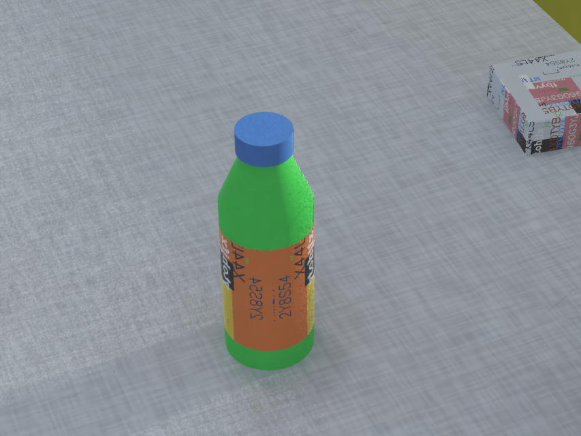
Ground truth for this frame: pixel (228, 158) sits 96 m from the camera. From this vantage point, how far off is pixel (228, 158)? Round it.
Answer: That 96 m doesn't fit this picture. I'd estimate 96 cm.
